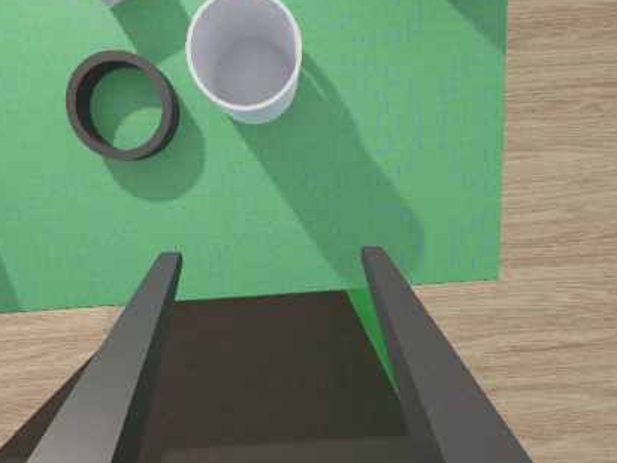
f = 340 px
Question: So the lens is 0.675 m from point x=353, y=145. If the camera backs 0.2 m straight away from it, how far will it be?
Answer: 0.875 m

